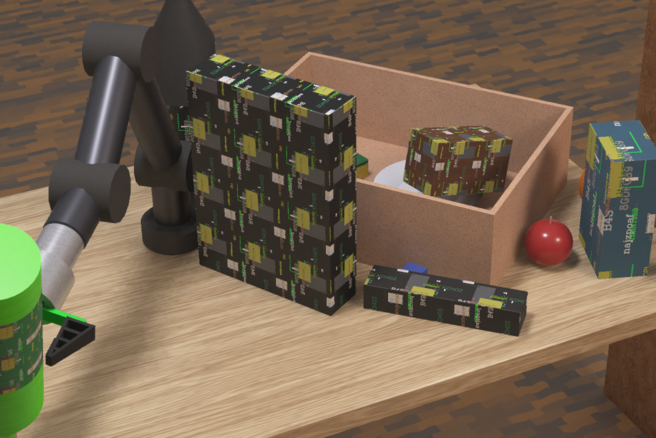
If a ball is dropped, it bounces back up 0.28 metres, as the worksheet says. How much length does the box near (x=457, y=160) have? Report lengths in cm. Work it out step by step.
Depth ~ 192.9 cm
Edge pixels: (405, 163), (508, 159)
Apparent size = sqrt((508 - 405)**2 + (163 - 159)**2) = 103 px
Focal length ~ 1450 px
Real size = depth * apparent size / focal length = 192.9 * 103 / 1450 = 13.7 cm
